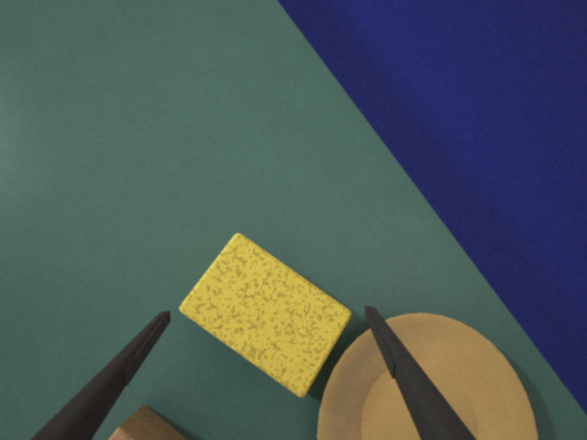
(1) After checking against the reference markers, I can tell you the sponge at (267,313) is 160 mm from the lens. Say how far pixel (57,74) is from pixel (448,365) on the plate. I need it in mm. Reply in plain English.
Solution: Straight line: 291 mm.
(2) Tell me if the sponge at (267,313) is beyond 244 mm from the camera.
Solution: No
